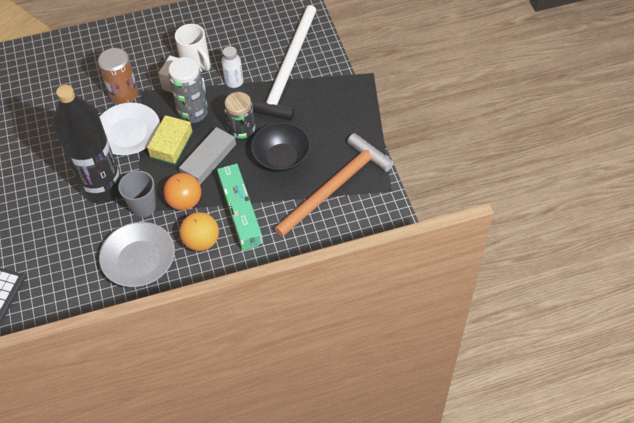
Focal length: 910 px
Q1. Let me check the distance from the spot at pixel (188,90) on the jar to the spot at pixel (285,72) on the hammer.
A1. 0.8 ft

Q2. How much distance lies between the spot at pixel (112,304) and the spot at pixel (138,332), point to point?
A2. 1.3 ft

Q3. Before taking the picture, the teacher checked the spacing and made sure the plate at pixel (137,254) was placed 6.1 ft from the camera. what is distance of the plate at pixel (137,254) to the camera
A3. 6.1 ft

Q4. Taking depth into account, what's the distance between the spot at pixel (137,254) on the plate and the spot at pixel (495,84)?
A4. 5.8 ft

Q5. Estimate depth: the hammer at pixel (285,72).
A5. 6.8 ft

